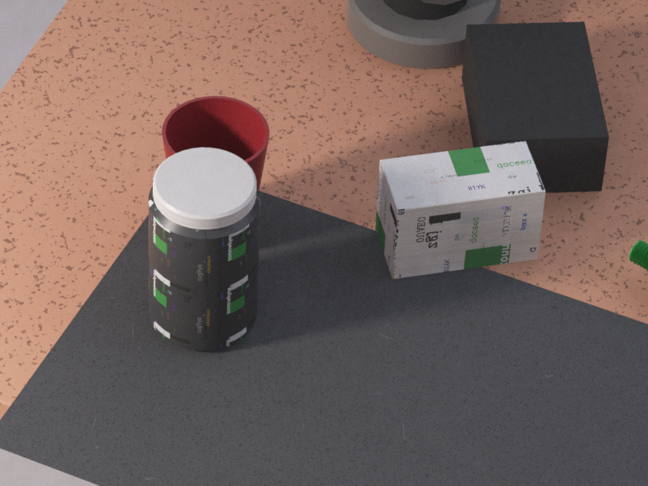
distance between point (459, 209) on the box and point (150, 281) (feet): 0.8
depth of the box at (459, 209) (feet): 8.2
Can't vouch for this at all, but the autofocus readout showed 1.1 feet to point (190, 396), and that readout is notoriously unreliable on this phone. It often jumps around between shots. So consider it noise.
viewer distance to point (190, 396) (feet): 8
